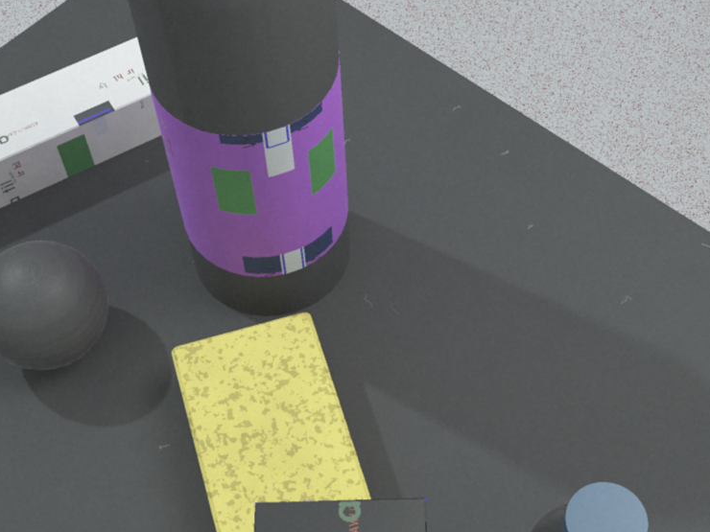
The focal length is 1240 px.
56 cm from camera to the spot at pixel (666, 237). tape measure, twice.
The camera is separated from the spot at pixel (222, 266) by 51.8 cm.
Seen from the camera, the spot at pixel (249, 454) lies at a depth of 47.8 cm.
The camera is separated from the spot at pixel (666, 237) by 56 cm.
